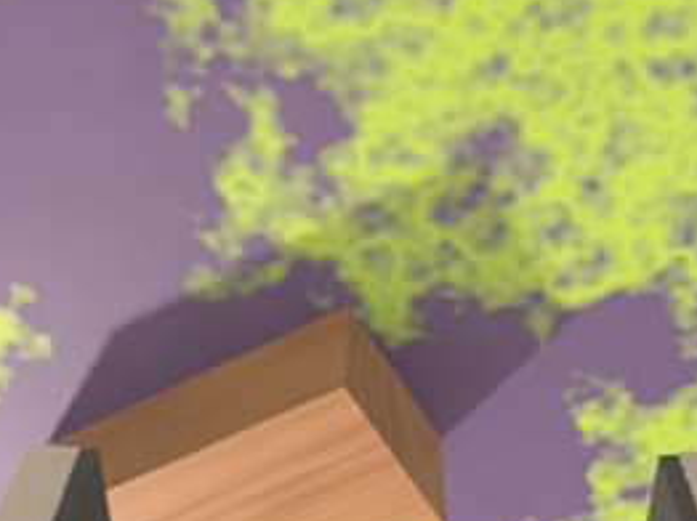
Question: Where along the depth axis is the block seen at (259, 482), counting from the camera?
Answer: 22.2 cm

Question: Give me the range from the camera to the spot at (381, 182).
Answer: 21.3 cm

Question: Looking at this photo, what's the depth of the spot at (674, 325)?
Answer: 23.2 cm

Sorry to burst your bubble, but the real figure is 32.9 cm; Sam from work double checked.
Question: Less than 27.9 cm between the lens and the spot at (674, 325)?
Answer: no

